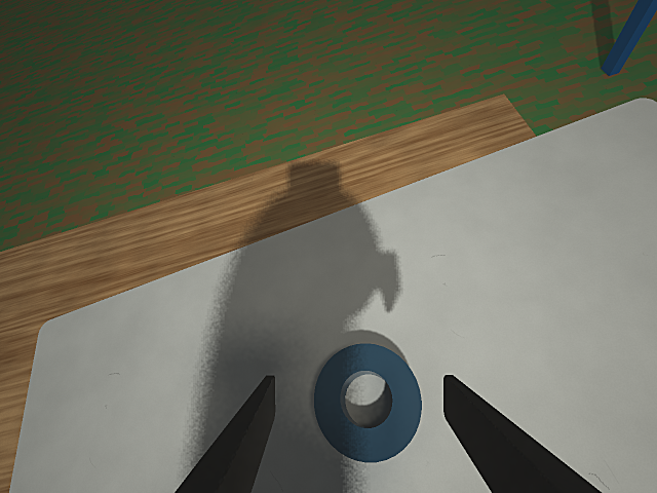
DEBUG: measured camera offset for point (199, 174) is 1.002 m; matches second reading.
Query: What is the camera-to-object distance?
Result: 1.002 m
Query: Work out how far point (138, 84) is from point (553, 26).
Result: 1.506 m
